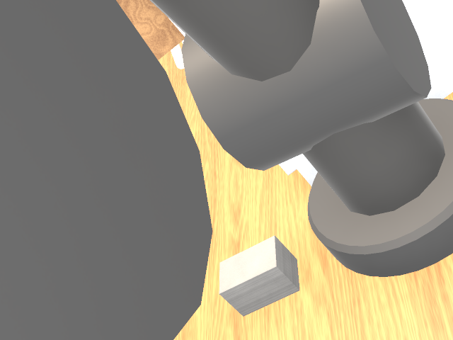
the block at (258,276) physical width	4.5 centimetres
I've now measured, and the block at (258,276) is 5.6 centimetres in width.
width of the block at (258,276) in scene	5.6 centimetres
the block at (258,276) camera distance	70.6 centimetres
